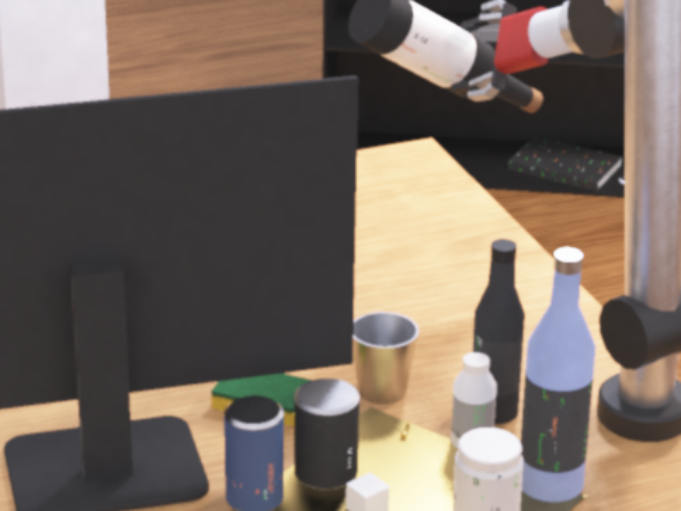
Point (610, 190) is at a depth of 4.32 metres.
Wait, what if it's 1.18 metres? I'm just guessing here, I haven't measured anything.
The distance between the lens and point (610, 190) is 4.32 metres.
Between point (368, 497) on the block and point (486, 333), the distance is 0.26 metres.
